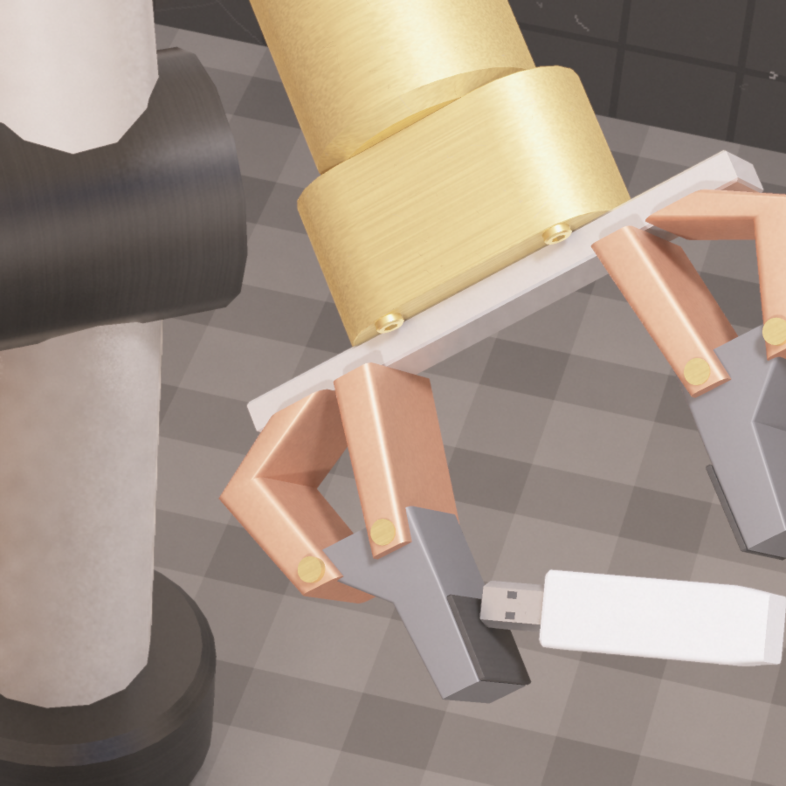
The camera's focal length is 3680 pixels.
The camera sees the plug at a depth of 0.615 m.
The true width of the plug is 0.013 m.
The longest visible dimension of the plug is 0.053 m.
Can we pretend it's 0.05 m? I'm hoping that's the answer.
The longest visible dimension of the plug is 0.053 m.
